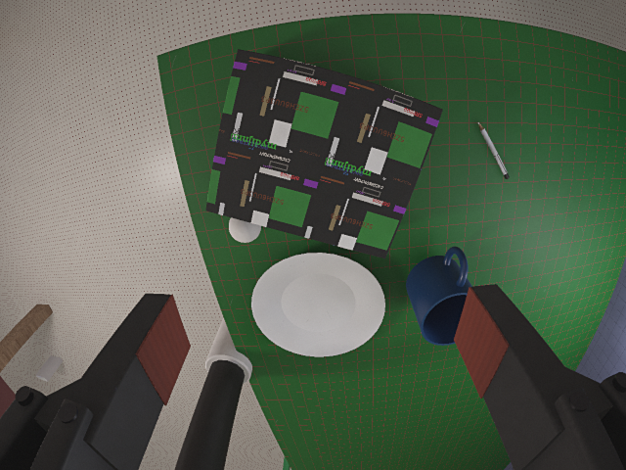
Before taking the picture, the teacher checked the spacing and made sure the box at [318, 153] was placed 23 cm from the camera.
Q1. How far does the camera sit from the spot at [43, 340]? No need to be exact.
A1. The camera is 131 cm from the spot at [43, 340].

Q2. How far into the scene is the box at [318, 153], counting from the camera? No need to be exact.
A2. Depth: 23 cm.

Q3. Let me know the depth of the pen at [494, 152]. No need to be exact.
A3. The camera is 27 cm from the pen at [494, 152].

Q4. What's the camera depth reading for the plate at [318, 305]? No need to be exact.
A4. It's 36 cm away.

